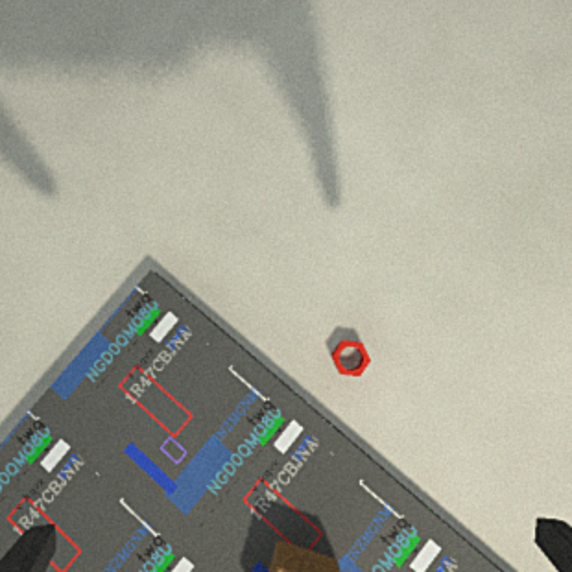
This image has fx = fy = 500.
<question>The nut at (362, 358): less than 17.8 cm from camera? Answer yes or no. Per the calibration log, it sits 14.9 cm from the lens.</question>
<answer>yes</answer>
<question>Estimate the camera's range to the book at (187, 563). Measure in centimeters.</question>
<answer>about 14.1 cm</answer>
